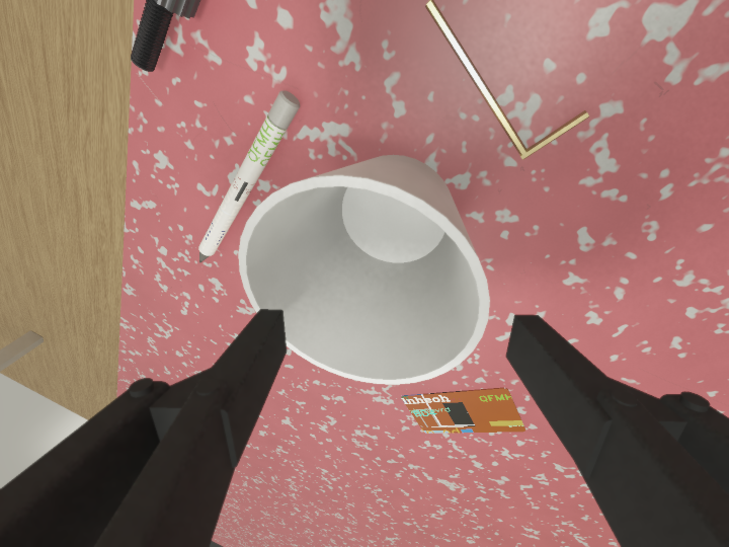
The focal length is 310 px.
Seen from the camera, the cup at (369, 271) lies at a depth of 0.178 metres.
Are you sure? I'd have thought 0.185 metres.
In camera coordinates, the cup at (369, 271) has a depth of 0.178 metres.
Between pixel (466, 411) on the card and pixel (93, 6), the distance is 1.422 metres.
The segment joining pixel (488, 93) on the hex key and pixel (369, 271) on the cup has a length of 0.101 metres.
